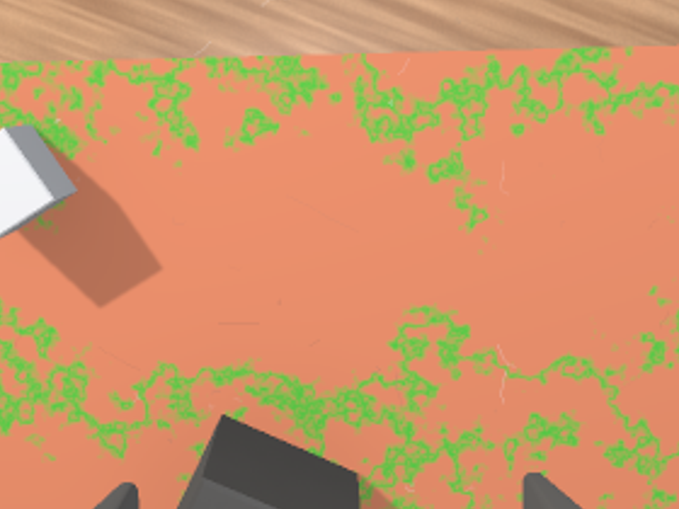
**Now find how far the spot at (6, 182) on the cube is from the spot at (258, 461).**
11 cm

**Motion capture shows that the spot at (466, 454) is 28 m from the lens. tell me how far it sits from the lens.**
I think there's been a mix-up: it looks like 28 cm, not 28 m.

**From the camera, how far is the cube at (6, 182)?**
24 cm

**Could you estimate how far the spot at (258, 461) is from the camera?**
25 cm

